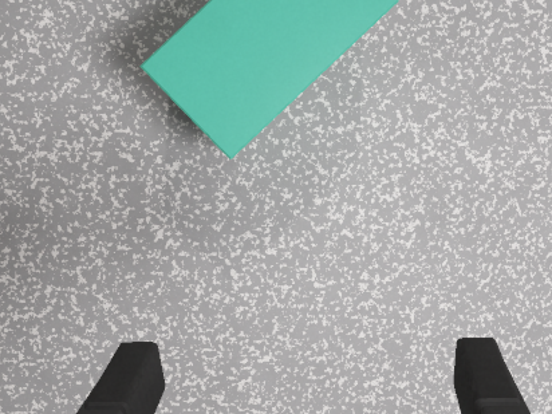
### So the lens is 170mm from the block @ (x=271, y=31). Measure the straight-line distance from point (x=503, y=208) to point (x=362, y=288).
Approximately 74mm.

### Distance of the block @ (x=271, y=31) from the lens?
170mm.

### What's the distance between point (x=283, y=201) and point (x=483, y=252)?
Approximately 95mm.

